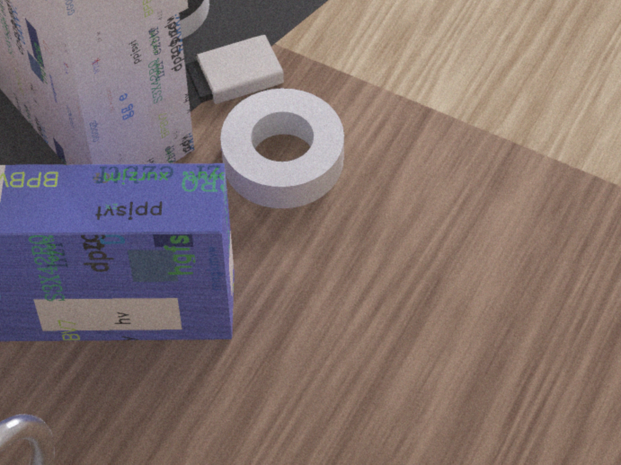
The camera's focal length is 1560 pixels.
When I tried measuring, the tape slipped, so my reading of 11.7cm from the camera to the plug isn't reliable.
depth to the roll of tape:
77.4cm
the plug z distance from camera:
82.5cm
